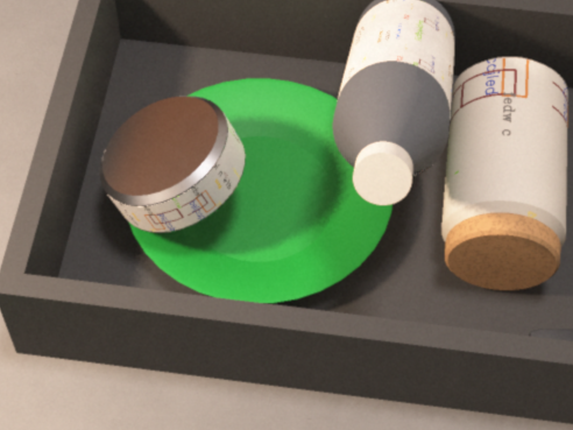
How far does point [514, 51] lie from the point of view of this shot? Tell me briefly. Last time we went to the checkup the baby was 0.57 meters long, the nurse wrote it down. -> About 0.834 meters from the camera.
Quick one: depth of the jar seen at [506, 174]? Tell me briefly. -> 0.73 meters.
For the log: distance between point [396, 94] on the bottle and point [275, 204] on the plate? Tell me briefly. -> roughly 0.155 meters
